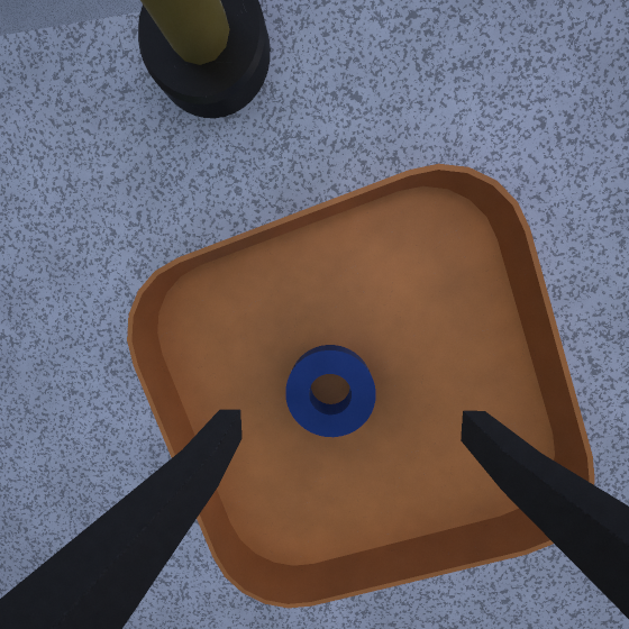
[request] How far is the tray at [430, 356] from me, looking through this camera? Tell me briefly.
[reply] Looks like 221 millimetres.
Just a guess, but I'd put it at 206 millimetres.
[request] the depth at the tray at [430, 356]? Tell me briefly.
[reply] It's roughly 221 millimetres from the lens.
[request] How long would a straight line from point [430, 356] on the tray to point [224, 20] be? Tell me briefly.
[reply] I'd say 271 millimetres.
